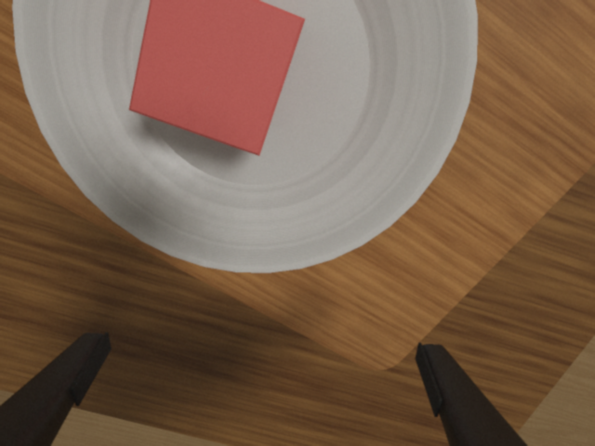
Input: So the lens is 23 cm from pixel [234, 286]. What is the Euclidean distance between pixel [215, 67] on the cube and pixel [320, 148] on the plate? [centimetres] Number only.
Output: 7
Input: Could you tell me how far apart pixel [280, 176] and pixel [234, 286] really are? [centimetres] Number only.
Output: 6.9
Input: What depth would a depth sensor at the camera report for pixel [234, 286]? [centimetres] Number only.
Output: 23
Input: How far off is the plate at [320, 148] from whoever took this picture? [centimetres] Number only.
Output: 19.4
